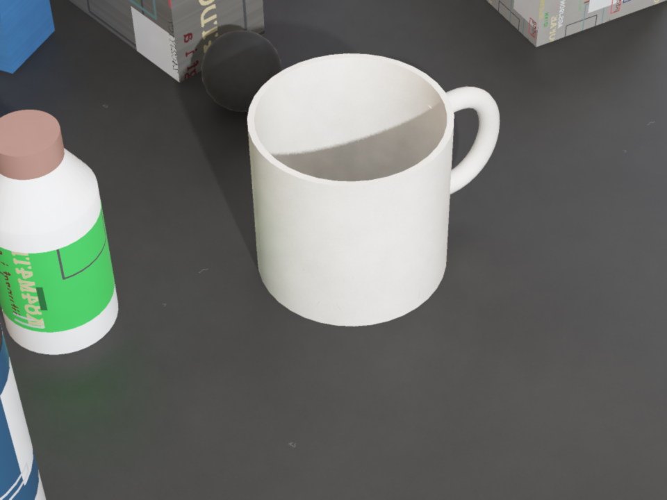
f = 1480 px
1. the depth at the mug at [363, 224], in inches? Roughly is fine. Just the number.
25
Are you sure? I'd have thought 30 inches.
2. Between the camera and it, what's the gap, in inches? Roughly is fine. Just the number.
25
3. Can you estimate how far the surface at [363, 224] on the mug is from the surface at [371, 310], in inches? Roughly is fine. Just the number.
2
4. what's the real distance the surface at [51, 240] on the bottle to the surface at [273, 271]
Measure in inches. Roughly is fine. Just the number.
4
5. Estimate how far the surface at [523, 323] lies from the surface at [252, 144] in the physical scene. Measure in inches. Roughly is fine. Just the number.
6
